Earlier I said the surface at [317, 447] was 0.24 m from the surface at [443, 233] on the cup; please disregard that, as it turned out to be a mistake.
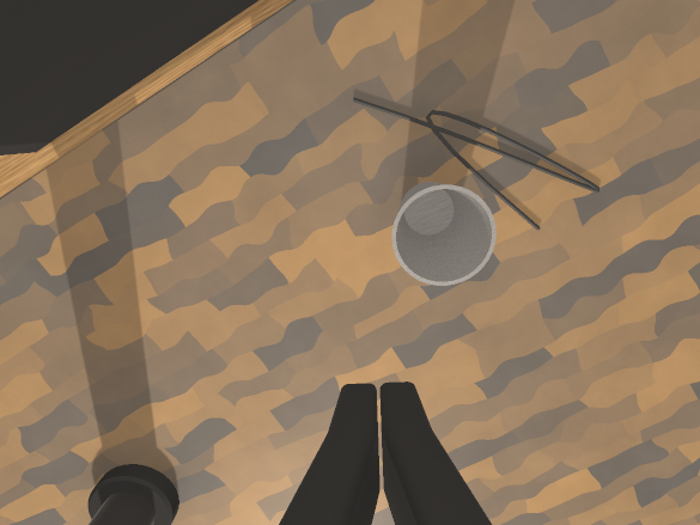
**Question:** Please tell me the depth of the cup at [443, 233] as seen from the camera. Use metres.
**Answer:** 0.4

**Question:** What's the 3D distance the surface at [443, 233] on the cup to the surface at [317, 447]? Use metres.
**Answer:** 0.266

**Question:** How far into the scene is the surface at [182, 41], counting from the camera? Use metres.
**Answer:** 1.158

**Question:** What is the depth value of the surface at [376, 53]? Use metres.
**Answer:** 0.37

